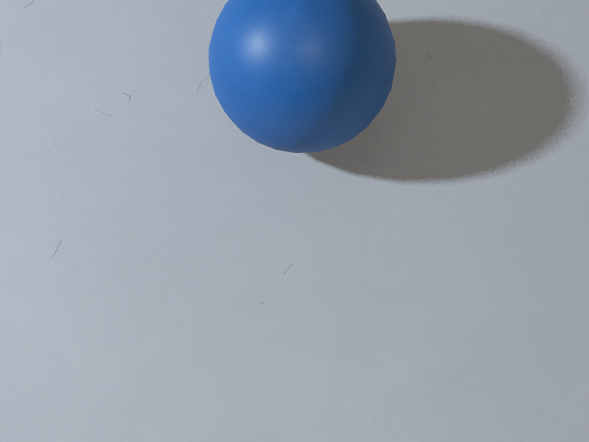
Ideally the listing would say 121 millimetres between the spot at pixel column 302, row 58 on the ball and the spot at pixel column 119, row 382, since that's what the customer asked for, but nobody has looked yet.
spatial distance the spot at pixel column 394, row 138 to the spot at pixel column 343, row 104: 46 millimetres
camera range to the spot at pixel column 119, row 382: 369 millimetres
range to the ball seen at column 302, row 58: 350 millimetres
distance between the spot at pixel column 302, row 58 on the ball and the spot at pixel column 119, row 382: 109 millimetres
